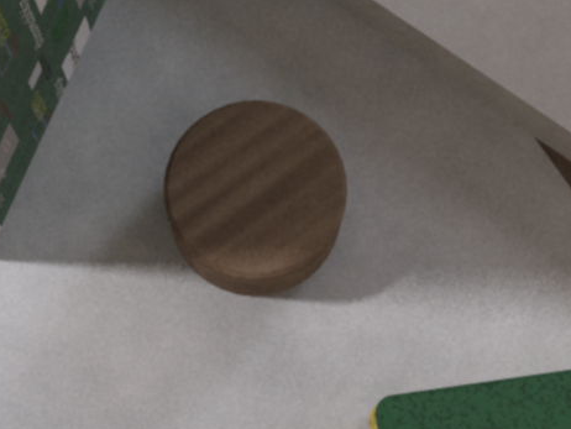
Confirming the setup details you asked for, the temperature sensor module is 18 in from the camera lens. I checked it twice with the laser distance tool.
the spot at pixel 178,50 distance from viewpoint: 14 in
